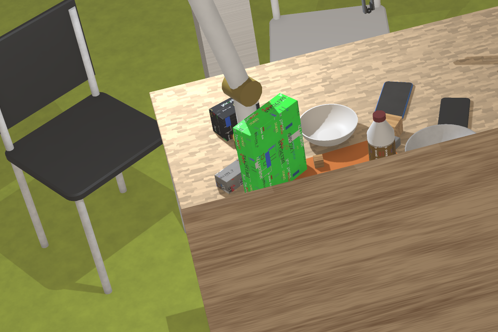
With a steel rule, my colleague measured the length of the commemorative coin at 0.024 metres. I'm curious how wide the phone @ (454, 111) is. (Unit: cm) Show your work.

Distance ≈ 271.7 cm
Edge pixels: (439, 109), (468, 113)
Size in the image = √((468 − 439)² + (113 − 109)²) = 29 px
Focal length ≈ 1070 px
Actual size = distance × size in the image ÷ focal length = 271.7 × 29 ÷ 1070 = 7.4 cm
